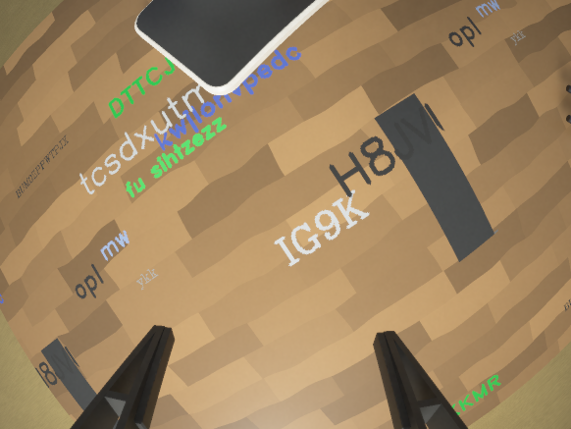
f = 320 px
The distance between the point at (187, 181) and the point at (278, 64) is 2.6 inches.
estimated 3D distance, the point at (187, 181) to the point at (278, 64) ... 2.6 inches.
